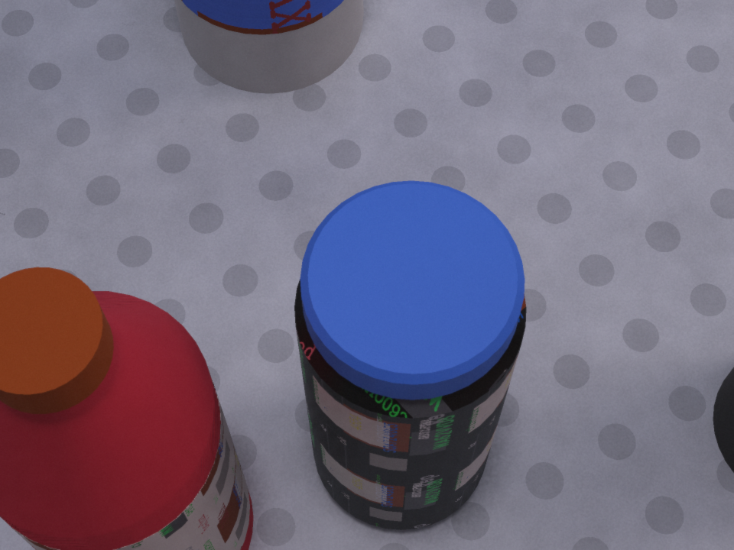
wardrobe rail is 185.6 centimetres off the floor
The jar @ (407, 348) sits 30.2 centimetres from the camera.
